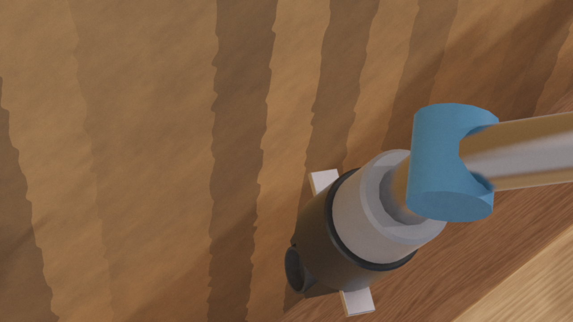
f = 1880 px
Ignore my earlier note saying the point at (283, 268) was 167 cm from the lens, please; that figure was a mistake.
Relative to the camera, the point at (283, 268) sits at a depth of 210 cm.
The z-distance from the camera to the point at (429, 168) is 119 cm.
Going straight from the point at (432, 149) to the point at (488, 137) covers 4 cm.
